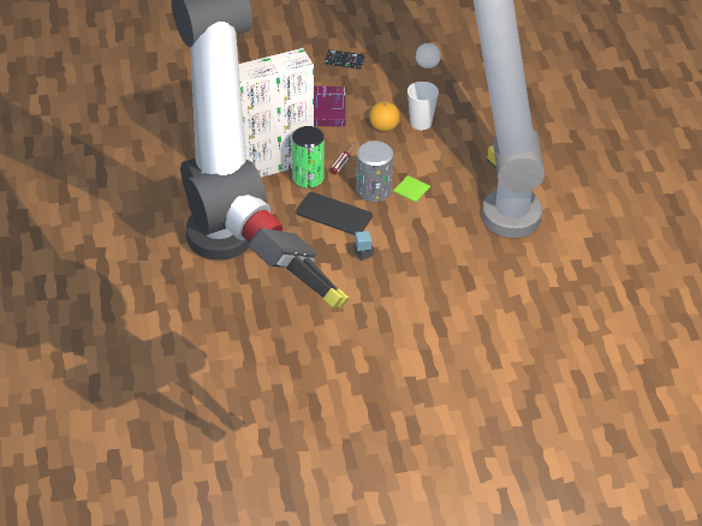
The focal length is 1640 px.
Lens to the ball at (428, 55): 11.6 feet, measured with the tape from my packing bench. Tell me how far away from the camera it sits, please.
You said it's 11.6 feet.
